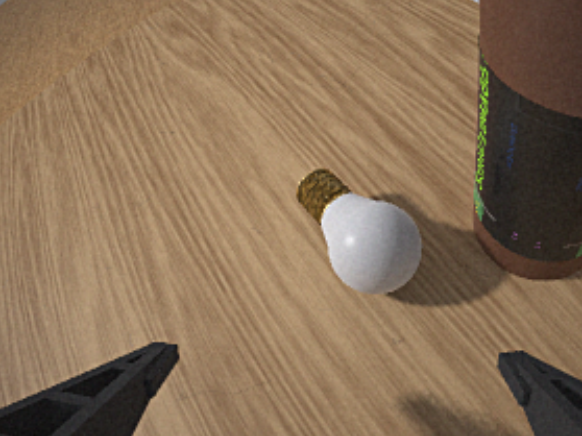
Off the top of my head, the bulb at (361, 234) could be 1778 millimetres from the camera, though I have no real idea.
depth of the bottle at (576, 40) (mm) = 68
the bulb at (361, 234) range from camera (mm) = 138
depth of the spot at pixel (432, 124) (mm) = 192
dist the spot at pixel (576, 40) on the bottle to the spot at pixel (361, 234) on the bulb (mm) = 85
